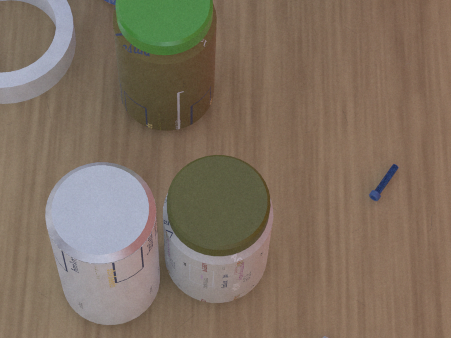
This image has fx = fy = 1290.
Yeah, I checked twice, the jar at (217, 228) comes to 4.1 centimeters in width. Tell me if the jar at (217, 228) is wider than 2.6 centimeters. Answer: Yes
